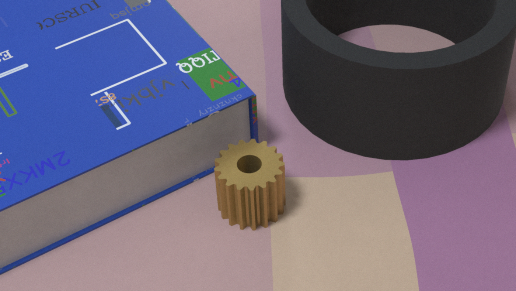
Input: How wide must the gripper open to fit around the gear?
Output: 2.5 centimetres or so.
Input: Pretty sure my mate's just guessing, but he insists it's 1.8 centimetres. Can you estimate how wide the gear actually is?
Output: About 2.5 centimetres.
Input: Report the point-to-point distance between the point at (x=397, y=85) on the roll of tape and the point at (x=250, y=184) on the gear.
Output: 6.5 centimetres or so.
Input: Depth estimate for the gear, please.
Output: Somewhere near 35 centimetres.
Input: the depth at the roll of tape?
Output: Around 35.7 centimetres.
